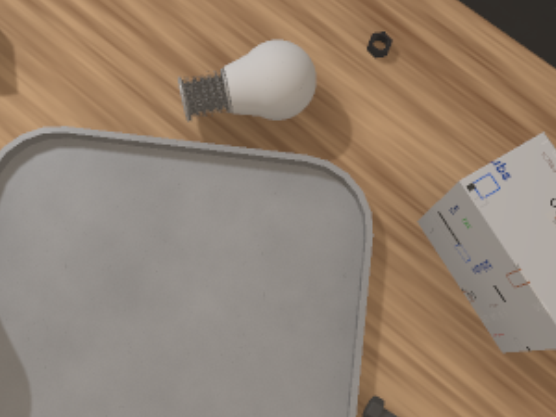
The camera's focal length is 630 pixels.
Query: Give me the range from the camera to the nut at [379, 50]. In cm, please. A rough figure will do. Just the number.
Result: 38
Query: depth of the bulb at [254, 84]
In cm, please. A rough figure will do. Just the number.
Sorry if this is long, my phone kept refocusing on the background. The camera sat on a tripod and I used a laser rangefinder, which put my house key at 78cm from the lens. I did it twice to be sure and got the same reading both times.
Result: 34
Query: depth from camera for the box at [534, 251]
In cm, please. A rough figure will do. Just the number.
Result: 27
